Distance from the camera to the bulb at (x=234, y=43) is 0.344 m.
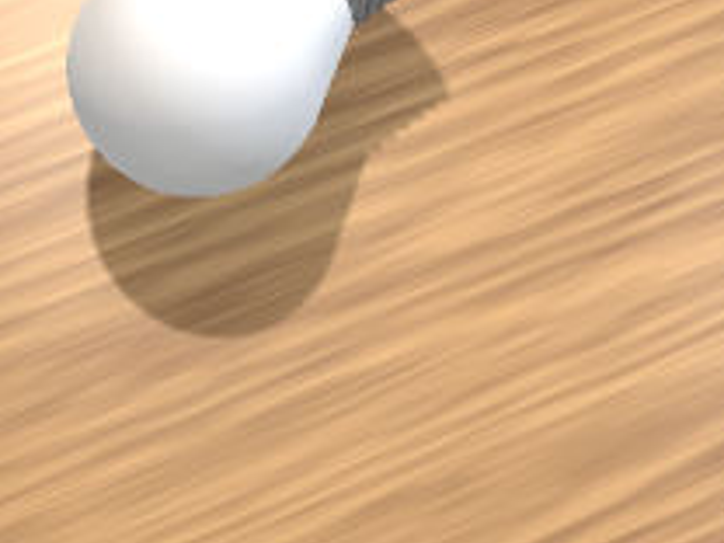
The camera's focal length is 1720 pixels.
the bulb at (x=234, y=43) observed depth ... 0.344 m
